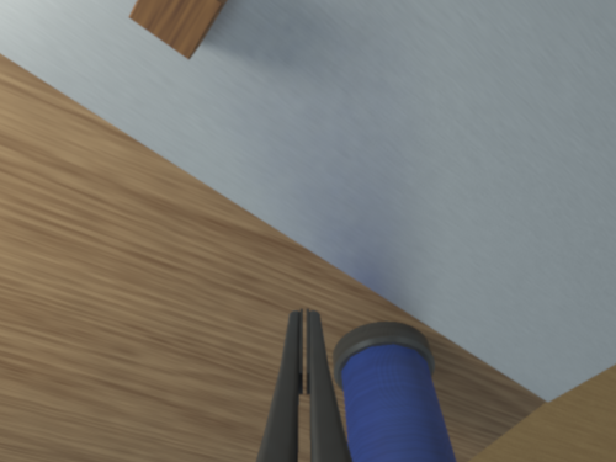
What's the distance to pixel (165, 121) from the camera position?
11.4 inches
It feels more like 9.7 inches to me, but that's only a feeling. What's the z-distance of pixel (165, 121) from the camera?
11.4 inches
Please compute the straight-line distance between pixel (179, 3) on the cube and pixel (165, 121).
3.4 inches
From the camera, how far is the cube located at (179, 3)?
8.6 inches
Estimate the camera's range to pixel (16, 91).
10.9 inches
